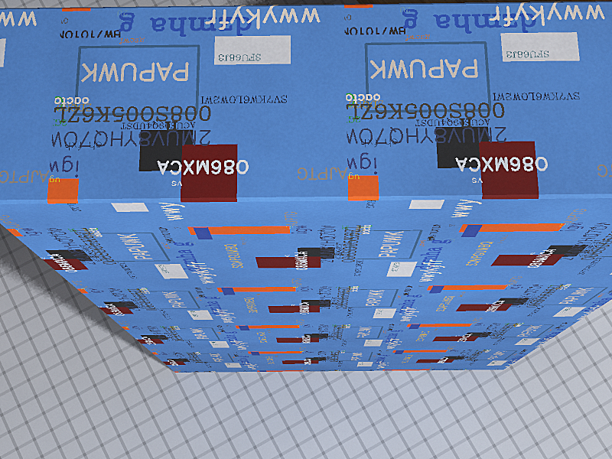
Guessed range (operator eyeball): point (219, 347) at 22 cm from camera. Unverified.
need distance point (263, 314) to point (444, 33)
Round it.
They're about 15 cm apart.

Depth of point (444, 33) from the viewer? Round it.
Roughly 22 cm.

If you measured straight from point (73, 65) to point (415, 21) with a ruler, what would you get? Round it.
My estimate is 8 cm.

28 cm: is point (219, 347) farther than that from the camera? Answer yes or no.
Yes

